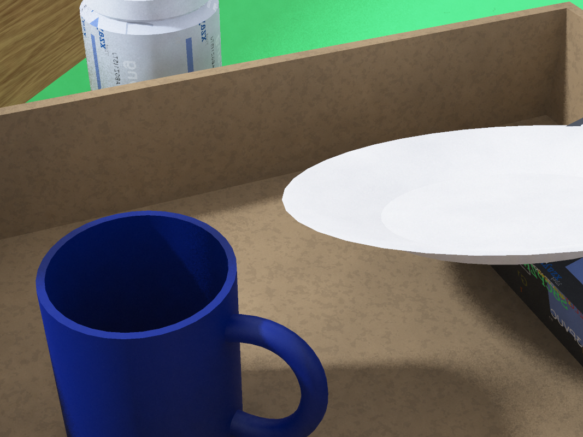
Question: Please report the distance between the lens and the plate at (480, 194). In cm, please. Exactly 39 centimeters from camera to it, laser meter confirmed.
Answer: 39

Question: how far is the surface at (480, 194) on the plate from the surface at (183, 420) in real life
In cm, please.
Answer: 16

